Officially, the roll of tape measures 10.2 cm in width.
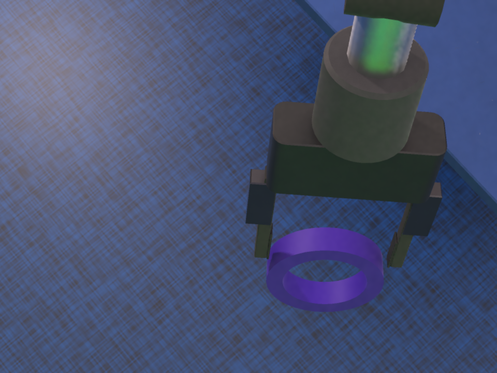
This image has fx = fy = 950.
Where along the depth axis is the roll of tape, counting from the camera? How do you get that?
Physical size ≈ 10.2 cm (as stated)
Edge pixels: (266, 269), (382, 269)
Apparent size = 382 - 266 = 116 px
Distance from the camera = focal length × physical size / apparent size = 950 × 10.2 / 116 = 83.5 cm
